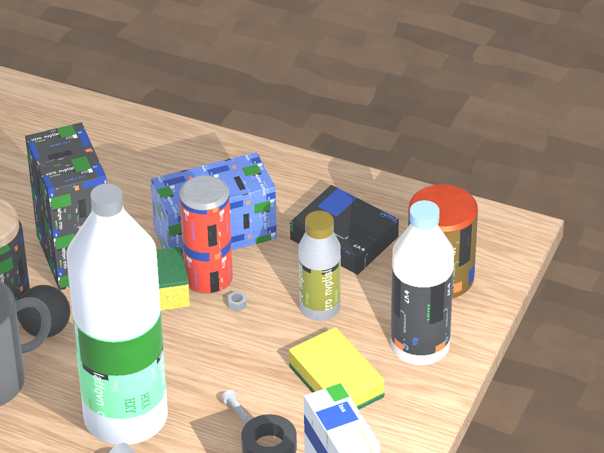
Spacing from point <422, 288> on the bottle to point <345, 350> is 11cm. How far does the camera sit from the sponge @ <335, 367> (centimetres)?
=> The sponge @ <335, 367> is at a depth of 240cm.
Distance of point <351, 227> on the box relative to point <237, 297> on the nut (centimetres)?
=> Measured point to point, point <237, 297> on the nut and point <351, 227> on the box are 14cm apart.
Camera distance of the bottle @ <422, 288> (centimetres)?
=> The z-distance from the camera to the bottle @ <422, 288> is 236cm.
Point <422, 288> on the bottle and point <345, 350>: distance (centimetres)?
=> Taking depth into account, point <422, 288> on the bottle and point <345, 350> are 11cm apart.
